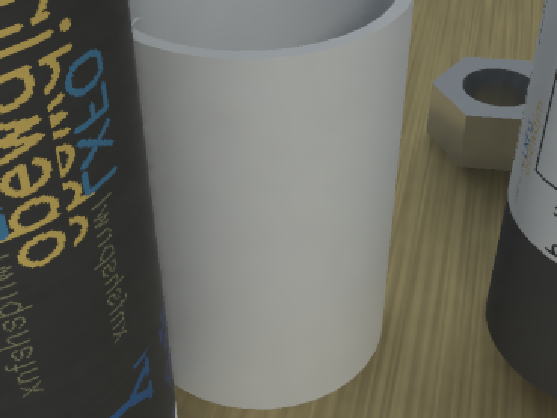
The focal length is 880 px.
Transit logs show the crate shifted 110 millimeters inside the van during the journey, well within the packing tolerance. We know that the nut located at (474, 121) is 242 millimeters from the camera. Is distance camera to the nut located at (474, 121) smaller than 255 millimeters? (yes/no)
Yes
